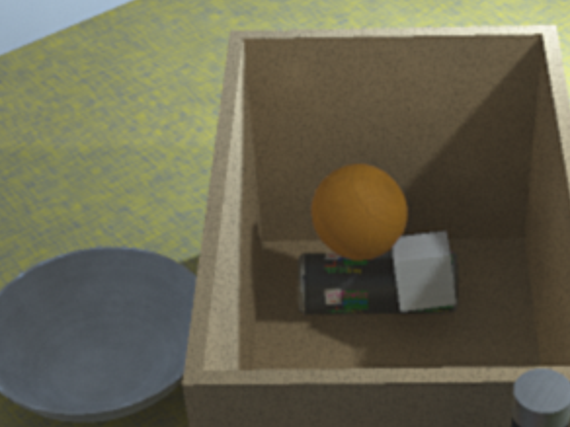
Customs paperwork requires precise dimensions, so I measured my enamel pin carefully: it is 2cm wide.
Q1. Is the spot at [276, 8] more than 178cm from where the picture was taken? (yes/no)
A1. no

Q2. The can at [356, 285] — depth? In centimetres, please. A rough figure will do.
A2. 109

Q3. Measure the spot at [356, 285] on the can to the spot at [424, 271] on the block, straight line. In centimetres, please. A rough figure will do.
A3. 8

